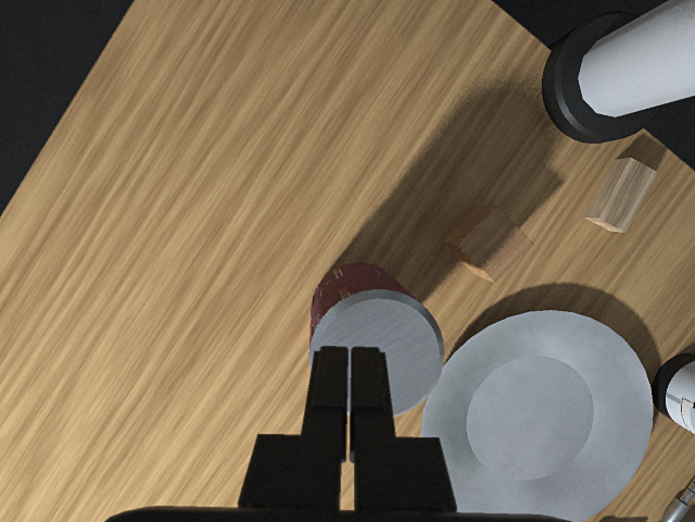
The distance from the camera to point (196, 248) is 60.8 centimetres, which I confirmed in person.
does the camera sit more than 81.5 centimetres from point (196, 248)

No

